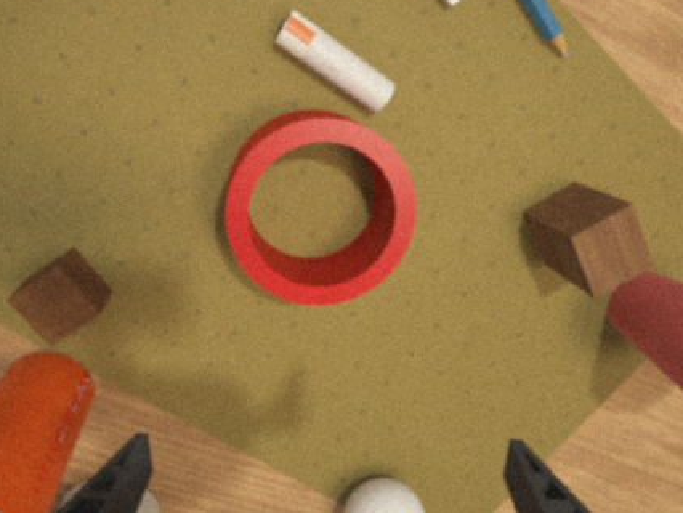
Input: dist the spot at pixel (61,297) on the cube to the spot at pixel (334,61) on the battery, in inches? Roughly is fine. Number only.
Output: 7
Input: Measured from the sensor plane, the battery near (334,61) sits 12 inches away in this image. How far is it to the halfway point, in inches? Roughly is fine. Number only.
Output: 6
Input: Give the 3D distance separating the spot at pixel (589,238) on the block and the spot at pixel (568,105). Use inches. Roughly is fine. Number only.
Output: 3
